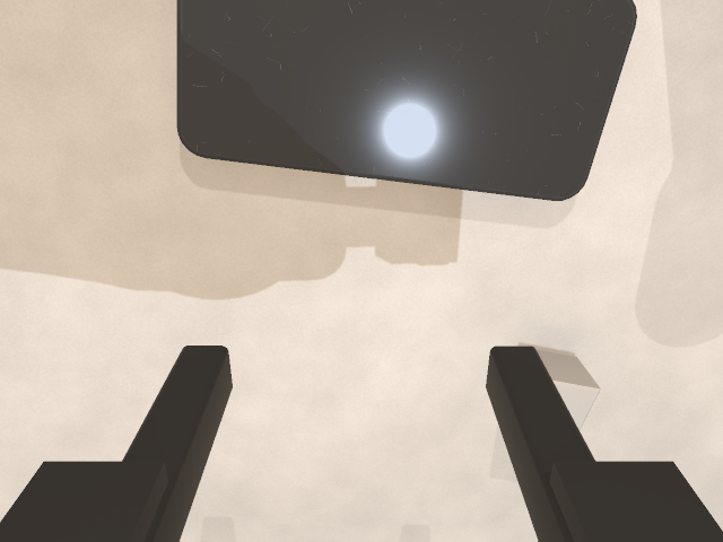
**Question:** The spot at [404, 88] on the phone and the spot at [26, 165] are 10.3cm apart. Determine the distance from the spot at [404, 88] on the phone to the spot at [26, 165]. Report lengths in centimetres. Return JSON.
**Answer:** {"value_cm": 10.3}

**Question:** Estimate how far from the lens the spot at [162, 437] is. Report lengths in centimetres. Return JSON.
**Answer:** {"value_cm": 9}

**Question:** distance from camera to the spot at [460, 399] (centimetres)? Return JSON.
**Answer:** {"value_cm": 18.9}

